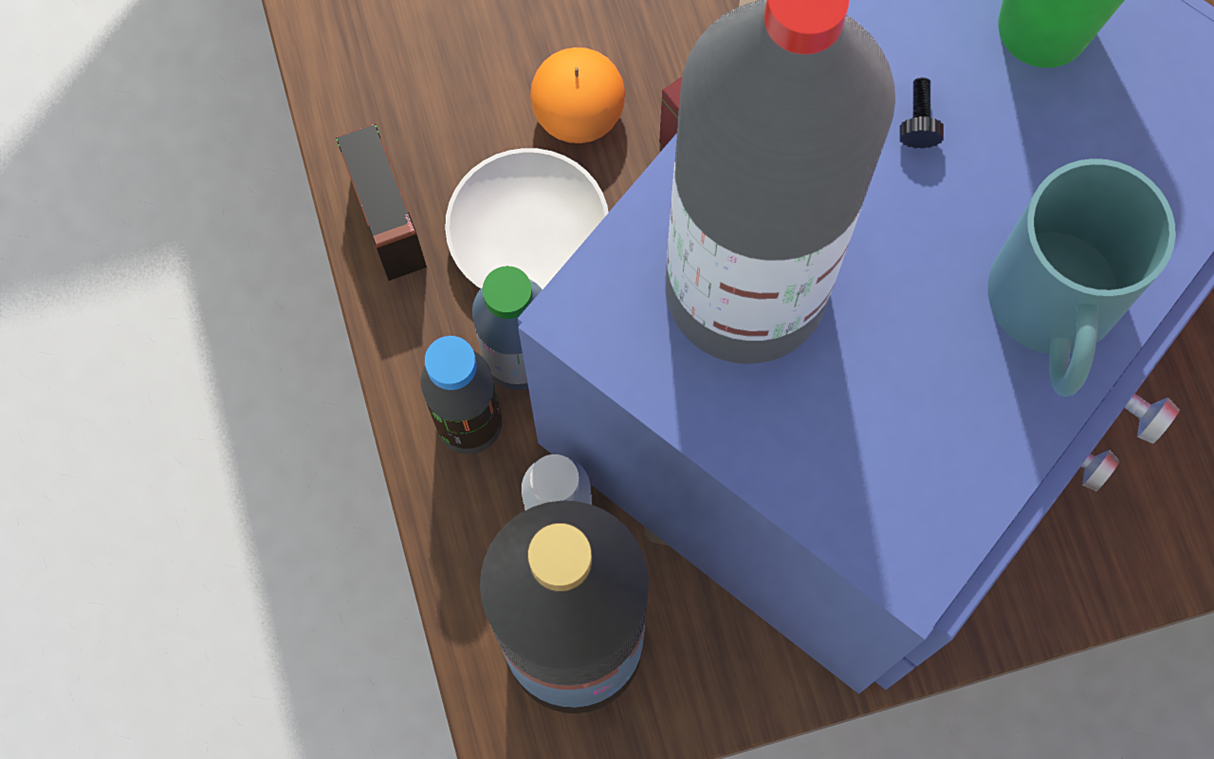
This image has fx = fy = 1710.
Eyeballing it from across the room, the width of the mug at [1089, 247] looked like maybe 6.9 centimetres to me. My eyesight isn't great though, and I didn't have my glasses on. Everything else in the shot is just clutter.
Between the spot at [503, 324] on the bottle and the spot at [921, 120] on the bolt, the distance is 29 centimetres.
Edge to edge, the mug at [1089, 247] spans 6.8 centimetres.
